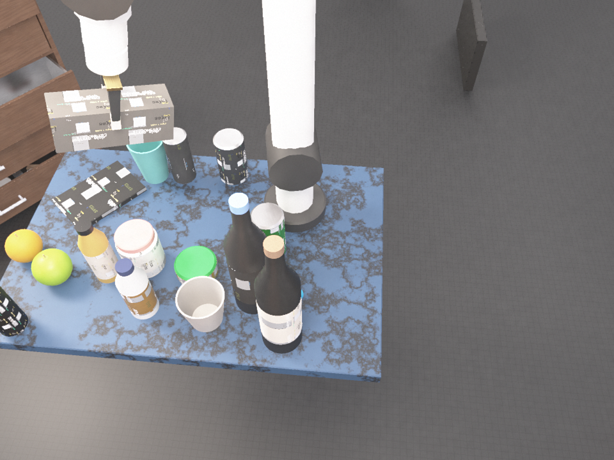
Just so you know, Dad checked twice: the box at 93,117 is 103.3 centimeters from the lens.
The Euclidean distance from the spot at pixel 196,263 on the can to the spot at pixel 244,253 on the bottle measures 26.1 centimeters.
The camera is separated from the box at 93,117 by 103.3 centimeters.
